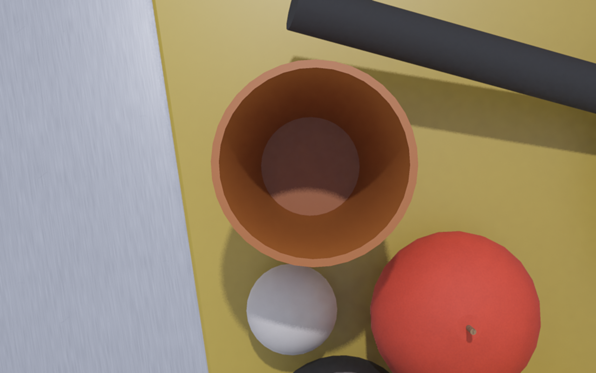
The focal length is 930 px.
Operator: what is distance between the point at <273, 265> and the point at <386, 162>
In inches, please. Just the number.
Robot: 3.9
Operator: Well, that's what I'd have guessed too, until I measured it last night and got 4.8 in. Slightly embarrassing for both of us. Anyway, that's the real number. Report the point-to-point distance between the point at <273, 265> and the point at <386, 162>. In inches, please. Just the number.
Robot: 4.8
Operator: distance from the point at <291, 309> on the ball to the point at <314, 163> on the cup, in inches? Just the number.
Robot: 3.8
